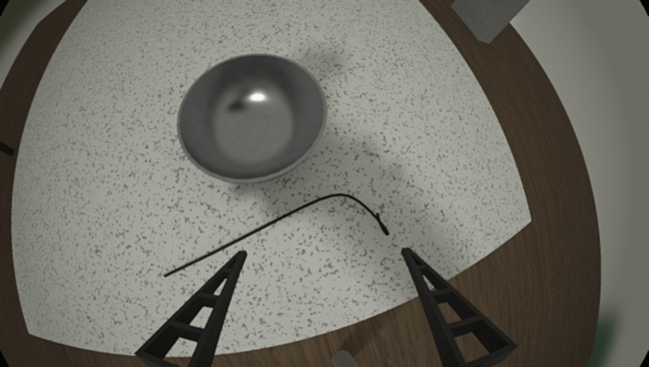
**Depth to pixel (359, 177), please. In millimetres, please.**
252

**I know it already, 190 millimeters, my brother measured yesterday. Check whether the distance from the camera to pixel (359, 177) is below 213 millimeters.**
Yes

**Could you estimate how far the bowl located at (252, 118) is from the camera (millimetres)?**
183

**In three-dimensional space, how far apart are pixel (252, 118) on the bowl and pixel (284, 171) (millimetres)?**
79

